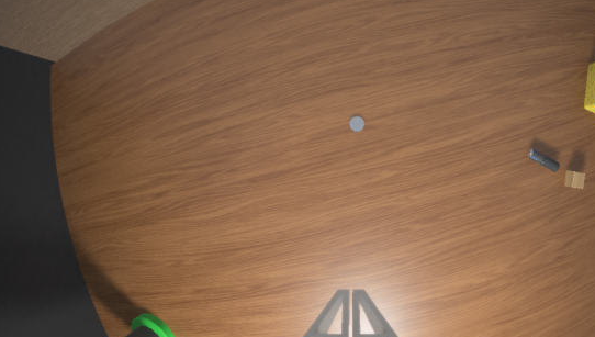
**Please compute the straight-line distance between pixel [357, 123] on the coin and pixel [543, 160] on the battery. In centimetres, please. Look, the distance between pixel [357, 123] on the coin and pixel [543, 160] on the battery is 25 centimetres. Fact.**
25cm

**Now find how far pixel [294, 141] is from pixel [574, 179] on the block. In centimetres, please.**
37.6cm

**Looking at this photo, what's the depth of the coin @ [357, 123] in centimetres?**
36.3cm

